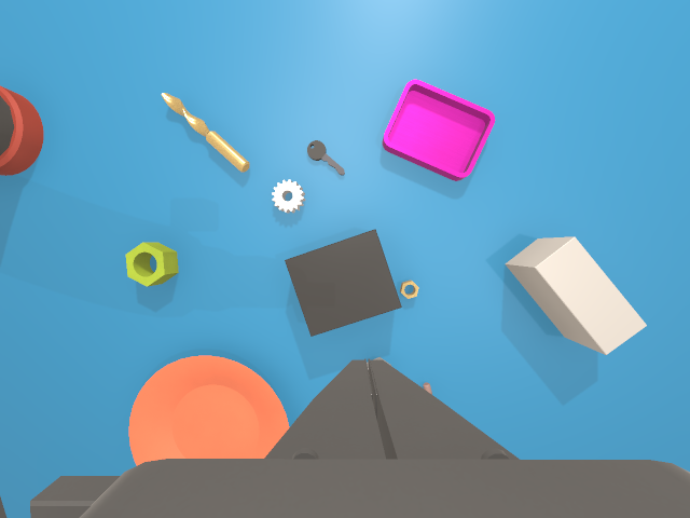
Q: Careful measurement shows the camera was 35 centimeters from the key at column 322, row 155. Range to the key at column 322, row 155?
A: 35 centimeters
